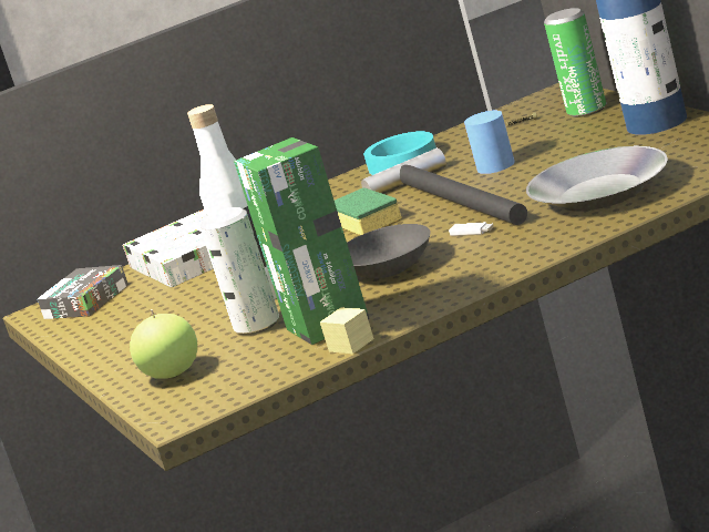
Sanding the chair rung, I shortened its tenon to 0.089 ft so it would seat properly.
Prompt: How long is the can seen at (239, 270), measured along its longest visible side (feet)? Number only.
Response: 0.5

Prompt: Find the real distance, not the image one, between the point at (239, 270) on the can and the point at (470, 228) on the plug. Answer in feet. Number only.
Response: 1

